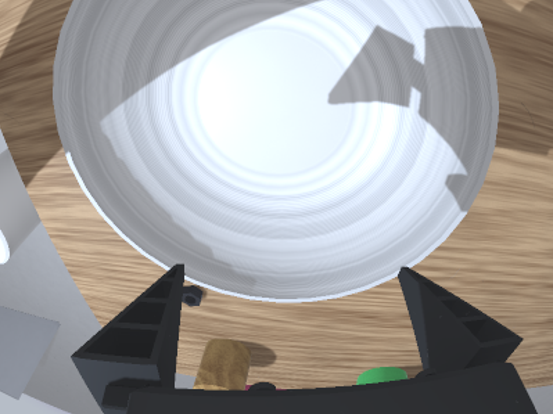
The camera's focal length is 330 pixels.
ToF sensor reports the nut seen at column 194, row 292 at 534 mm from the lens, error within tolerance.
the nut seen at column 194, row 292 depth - 534 mm
